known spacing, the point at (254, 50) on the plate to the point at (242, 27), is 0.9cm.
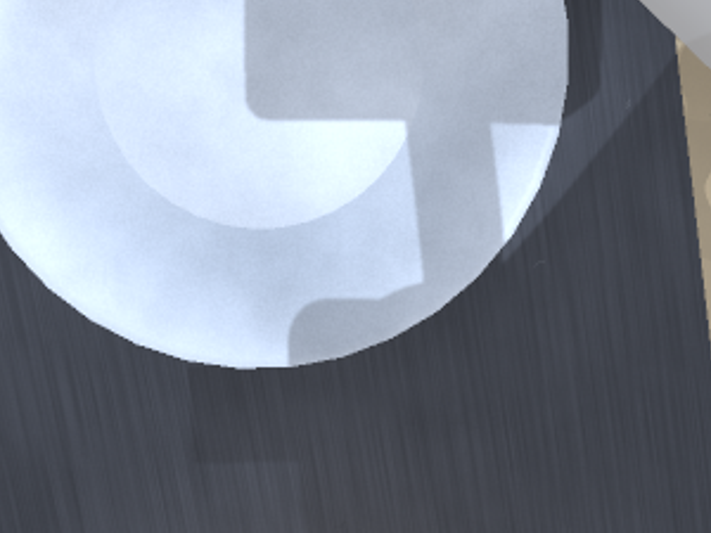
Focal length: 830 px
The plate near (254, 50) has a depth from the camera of 27.9cm.
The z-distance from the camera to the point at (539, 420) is 31.2cm.
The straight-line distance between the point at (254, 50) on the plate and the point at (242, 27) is 0.9cm.
